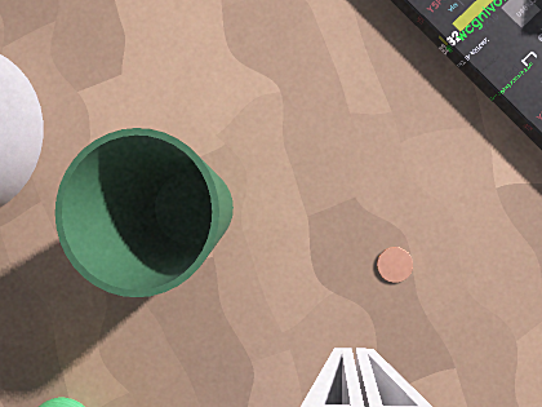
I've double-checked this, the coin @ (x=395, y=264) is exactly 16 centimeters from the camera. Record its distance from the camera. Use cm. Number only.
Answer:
16
